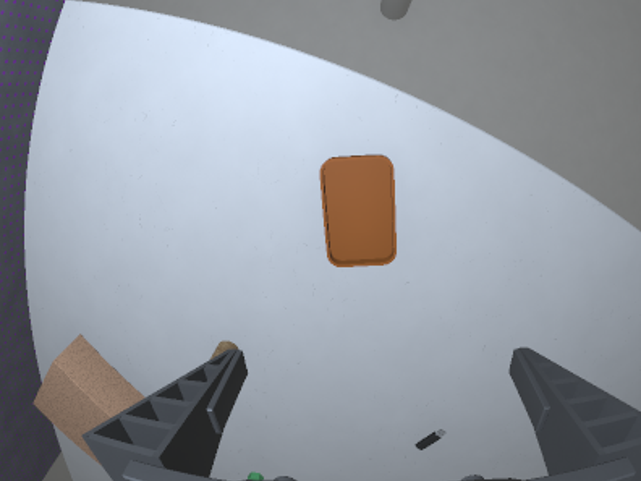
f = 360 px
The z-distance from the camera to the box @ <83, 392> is 44.6 centimeters.
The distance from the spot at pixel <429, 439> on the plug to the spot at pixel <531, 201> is 38.9 centimeters.
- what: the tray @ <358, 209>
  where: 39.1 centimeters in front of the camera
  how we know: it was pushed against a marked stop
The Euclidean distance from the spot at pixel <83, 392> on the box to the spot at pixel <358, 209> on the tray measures 49.4 centimeters.
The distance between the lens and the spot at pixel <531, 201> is 36.6 centimeters.
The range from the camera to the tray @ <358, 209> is 39.1 centimeters.
